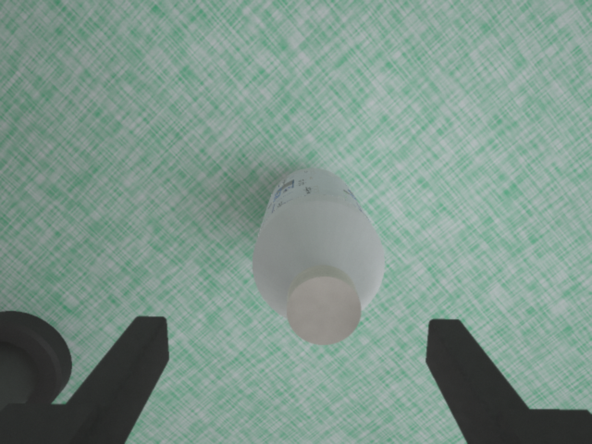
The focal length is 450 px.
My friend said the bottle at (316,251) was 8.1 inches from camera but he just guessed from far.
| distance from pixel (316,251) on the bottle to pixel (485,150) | 7.9 inches |
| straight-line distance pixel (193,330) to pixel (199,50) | 8.7 inches |
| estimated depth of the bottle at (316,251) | 7.8 inches |
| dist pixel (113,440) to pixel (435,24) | 12.3 inches |
